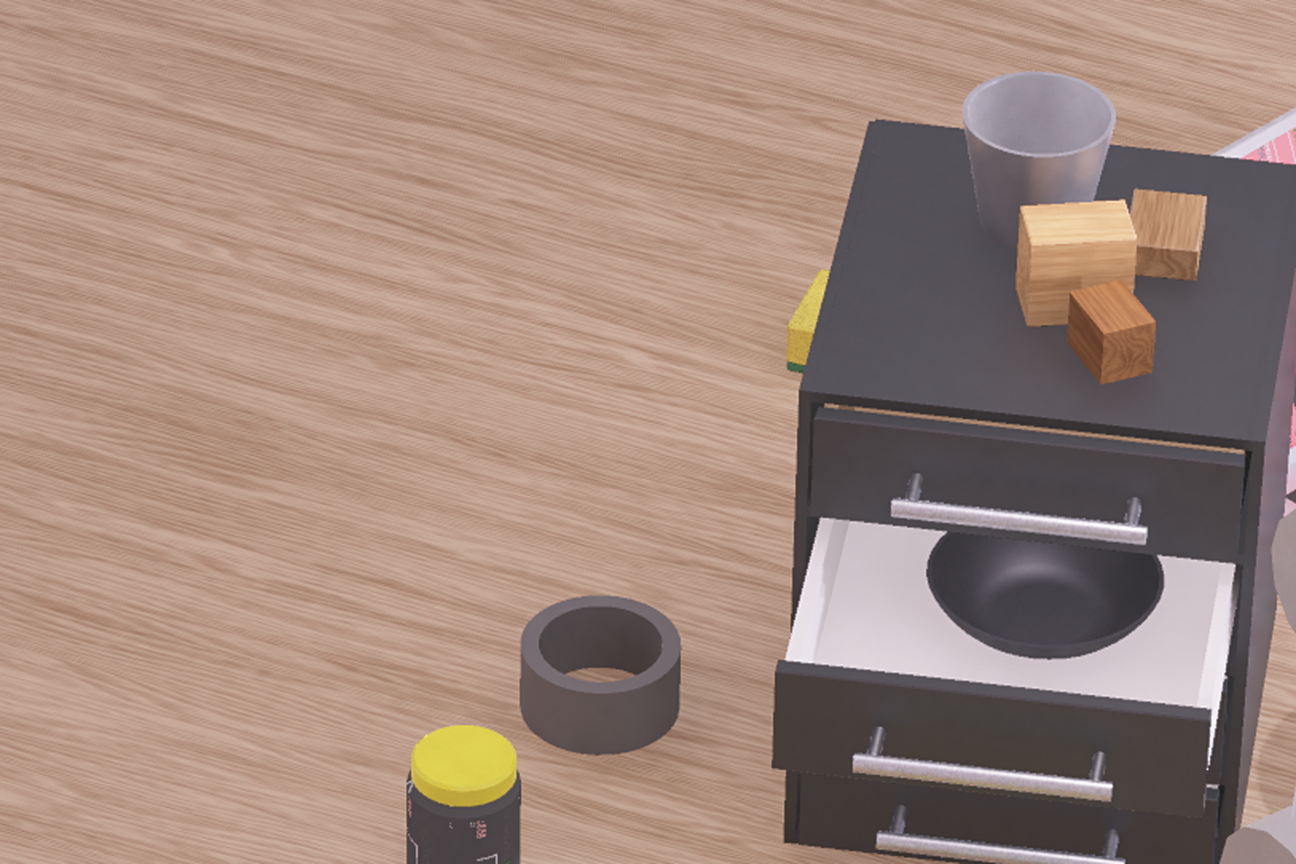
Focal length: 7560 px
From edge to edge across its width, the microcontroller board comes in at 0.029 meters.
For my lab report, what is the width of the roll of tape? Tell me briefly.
Somewhere near 0.1 meters.
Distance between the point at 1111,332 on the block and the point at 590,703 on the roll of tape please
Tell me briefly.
approx 0.45 meters
